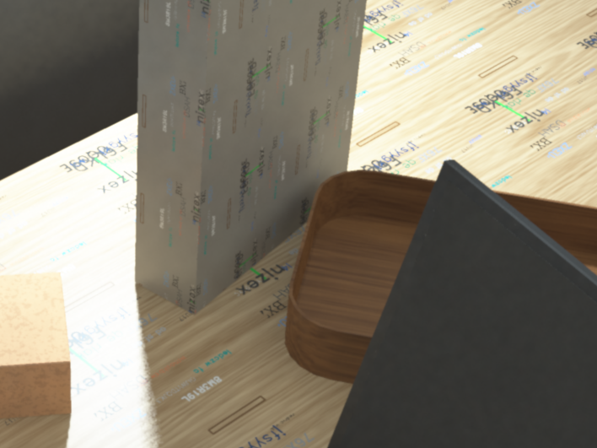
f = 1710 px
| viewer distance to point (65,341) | 42.8 in. |
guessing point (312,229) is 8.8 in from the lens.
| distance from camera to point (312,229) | 48.4 in. |
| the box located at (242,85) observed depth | 43.5 in. |
